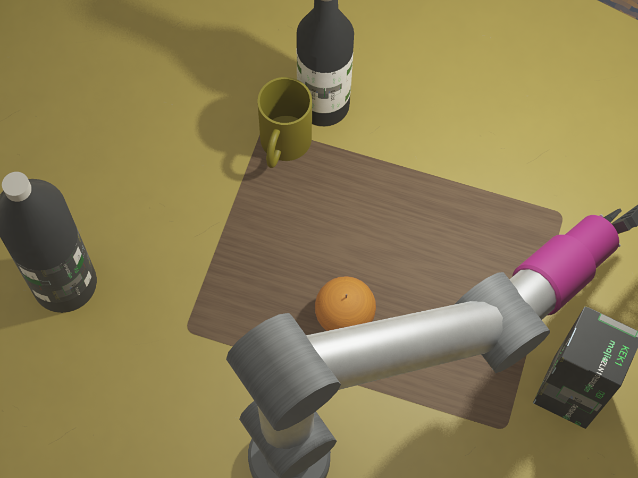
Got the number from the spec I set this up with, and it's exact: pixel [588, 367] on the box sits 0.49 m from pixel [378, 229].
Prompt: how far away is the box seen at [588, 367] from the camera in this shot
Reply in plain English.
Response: The depth is 1.78 m.

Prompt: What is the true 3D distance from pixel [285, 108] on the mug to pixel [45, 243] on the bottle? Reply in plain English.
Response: It comes to 0.55 m.

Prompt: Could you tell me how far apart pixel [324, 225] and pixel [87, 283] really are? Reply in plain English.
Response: It comes to 0.41 m.

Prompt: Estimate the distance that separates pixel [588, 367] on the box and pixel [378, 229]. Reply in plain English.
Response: Straight line: 0.49 m.

